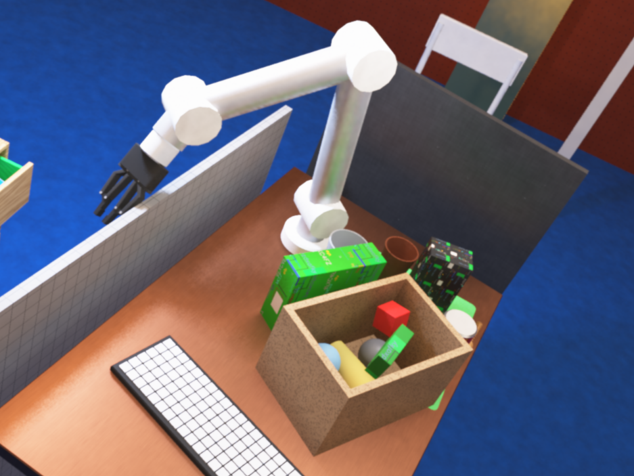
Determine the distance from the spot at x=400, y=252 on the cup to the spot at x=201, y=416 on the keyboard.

0.62 m.

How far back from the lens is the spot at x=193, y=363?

1.35 m.

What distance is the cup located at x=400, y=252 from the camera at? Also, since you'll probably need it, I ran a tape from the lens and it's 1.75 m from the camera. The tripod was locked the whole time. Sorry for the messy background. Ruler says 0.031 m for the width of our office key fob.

1.75 m.

